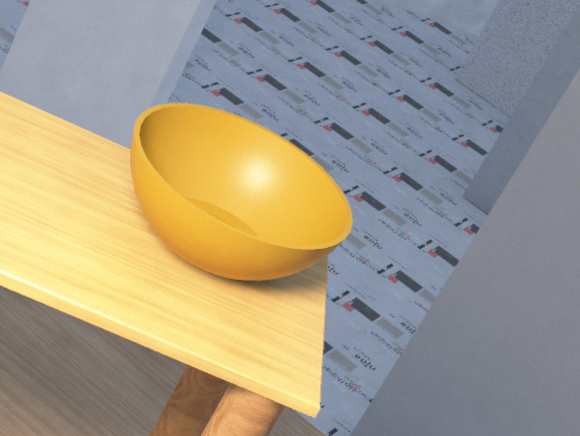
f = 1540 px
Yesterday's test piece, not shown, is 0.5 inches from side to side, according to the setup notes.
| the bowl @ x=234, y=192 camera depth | 32.6 inches |
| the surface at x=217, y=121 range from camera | 32.4 inches |
